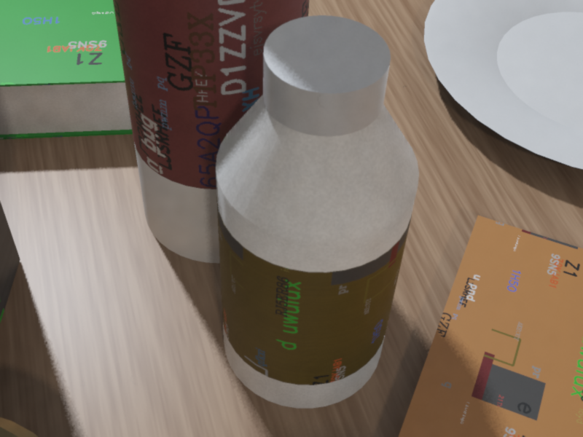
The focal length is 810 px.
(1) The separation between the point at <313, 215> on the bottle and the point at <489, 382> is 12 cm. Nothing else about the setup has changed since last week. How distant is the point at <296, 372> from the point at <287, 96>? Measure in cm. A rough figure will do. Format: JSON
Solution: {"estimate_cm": 12}
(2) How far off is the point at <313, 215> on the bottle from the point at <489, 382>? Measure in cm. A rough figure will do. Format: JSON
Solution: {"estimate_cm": 12}
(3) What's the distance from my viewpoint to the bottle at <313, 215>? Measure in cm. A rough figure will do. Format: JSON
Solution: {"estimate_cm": 25}
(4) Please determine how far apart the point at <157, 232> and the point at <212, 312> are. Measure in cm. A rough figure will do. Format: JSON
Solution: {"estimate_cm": 5}
